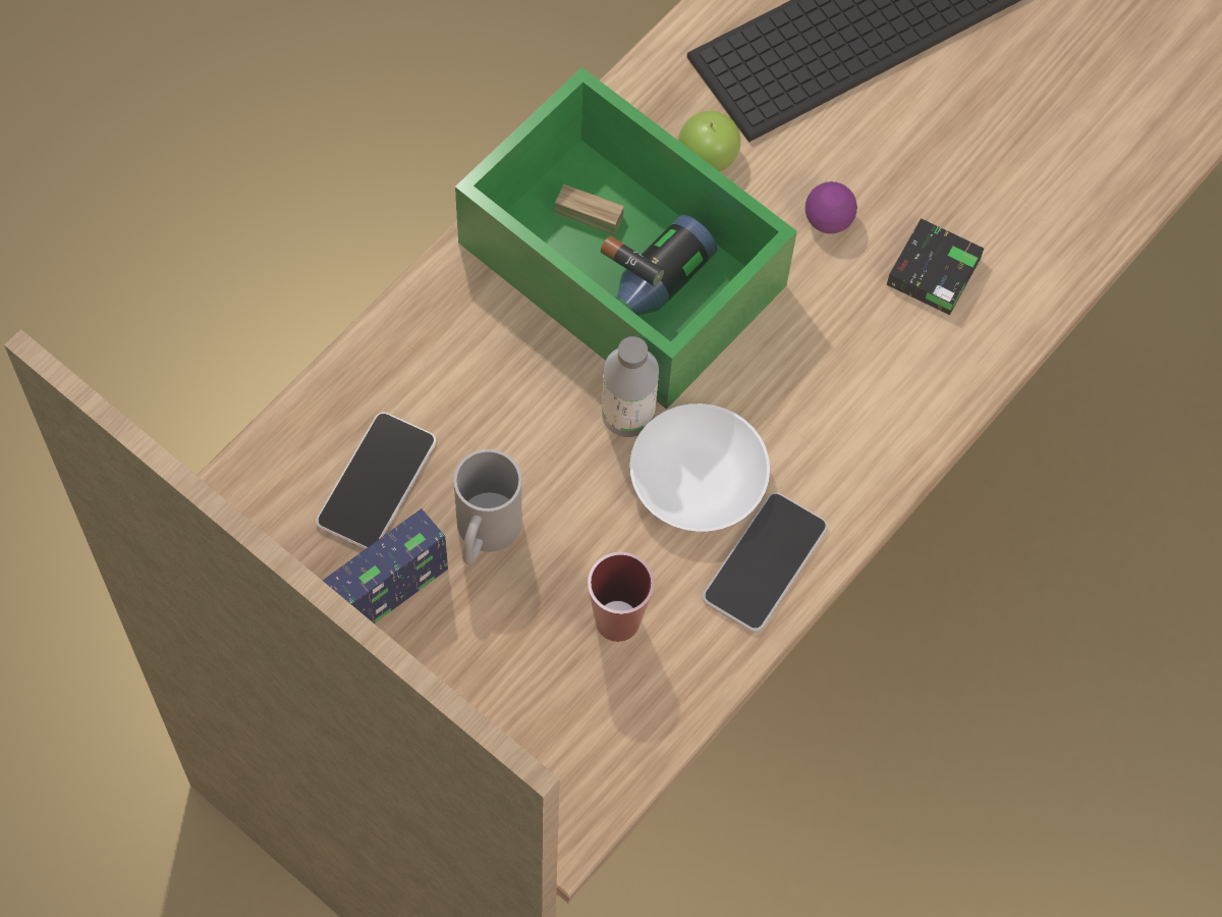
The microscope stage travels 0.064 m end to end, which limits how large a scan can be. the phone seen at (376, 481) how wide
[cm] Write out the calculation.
Distance from the camera ≈ 261.5 cm
Opposite edges: (347, 465), (405, 498)
Size in the image = √((405 - 347)² + (498 - 465)²) = 67 px
Focal length ≈ 2520 px
True size = distance from the camera × size in the image / focal length = 261.5 × 67 / 2520 = 7.0 cm
